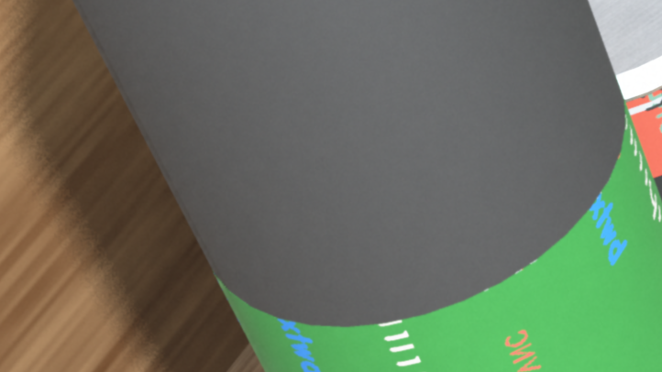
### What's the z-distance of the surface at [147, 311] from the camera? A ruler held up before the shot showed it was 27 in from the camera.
27 in

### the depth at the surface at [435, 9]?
17.2 in

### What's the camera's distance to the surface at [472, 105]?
17.7 in

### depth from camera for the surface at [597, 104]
18.8 in

